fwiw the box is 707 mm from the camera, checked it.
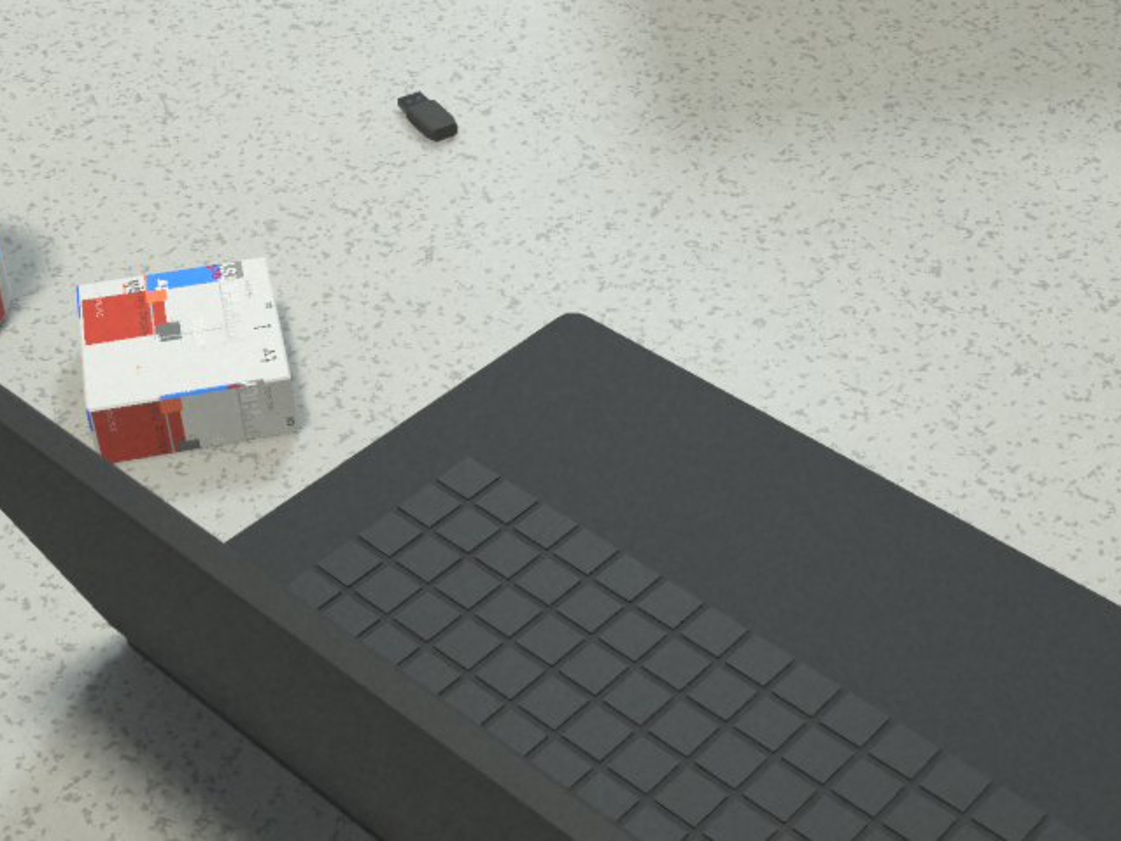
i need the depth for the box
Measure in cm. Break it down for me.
Depth ≈ 70.7 cm (given)
Answer: 70.7 cm
